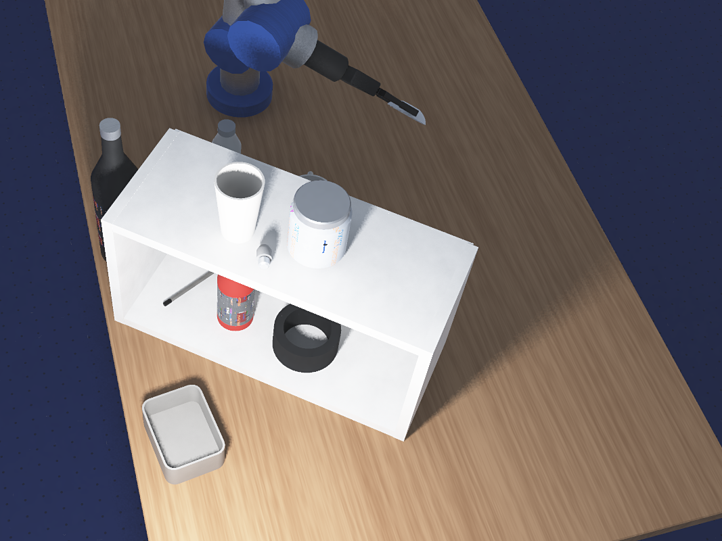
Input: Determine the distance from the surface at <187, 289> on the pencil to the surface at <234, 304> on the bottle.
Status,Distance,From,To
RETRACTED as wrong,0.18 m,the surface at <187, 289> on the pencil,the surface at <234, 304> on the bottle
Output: roughly 0.13 m
